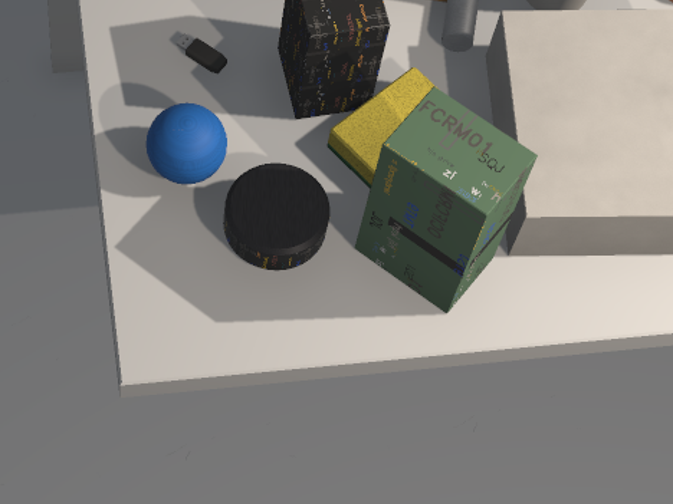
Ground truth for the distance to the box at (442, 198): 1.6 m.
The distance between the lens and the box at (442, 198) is 1.6 m.
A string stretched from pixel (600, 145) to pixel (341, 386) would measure 1.3 m.
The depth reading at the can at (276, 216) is 1.7 m.
